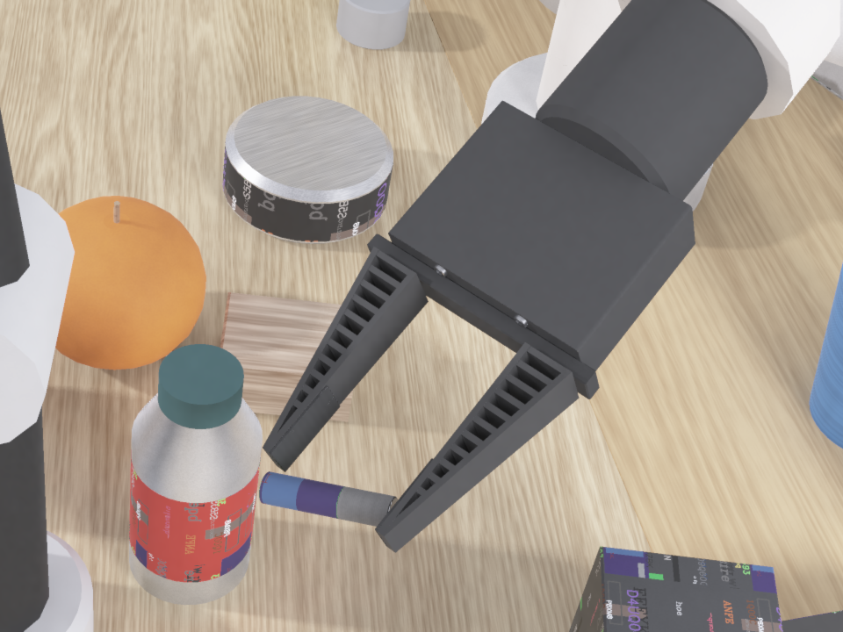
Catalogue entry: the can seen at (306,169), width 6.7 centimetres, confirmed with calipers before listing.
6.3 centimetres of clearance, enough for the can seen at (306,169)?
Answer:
No
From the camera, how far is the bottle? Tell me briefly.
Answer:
The depth is 44.9 centimetres.
